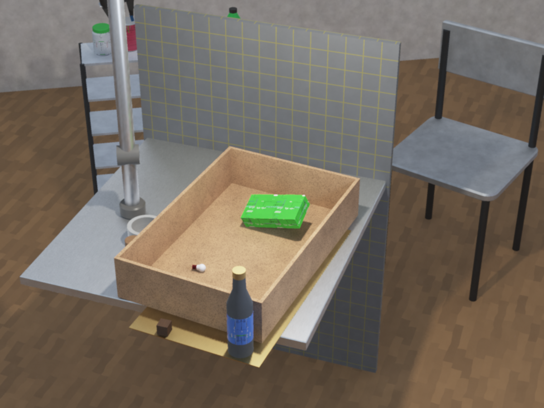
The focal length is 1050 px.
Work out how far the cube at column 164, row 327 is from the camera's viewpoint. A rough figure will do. About 246 centimetres
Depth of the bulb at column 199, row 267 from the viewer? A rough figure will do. About 267 centimetres
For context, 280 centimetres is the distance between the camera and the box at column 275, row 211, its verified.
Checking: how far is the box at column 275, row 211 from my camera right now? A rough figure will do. 280 centimetres
